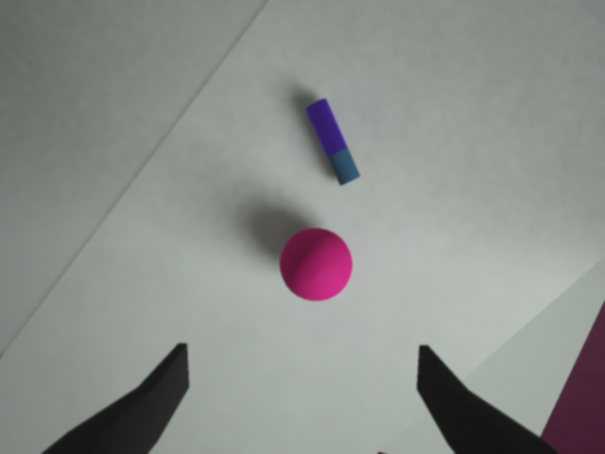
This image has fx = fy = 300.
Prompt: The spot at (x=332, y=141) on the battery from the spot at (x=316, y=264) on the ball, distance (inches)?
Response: 3.7 inches

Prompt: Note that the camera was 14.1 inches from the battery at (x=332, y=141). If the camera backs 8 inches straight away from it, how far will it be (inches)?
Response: 22.1 inches

